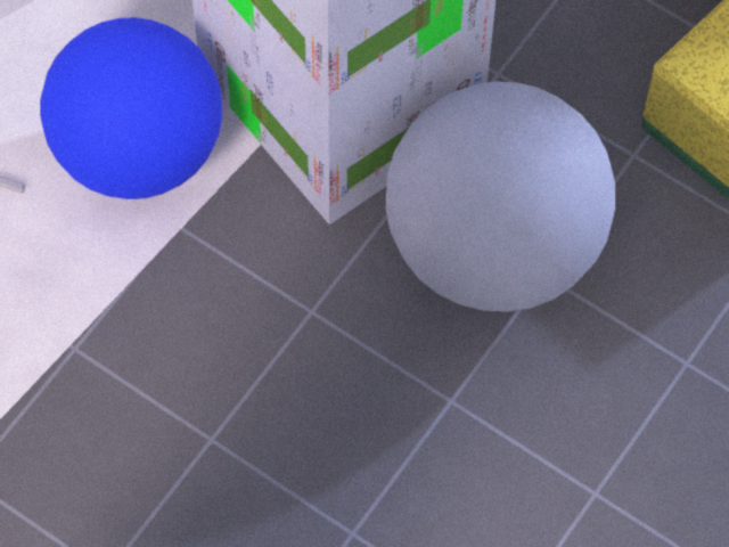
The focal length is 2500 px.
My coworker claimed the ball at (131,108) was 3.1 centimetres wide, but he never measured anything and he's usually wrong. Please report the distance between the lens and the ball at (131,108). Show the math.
Actual span ≈ 5.6 cm
Endpoints: (40, 108), (221, 108)
Span in pixels = 221 − 40 = 181 px
Distance = focal length × actual span / span in pixels = 2500 × 5.6 / 181 = 77.3 cm
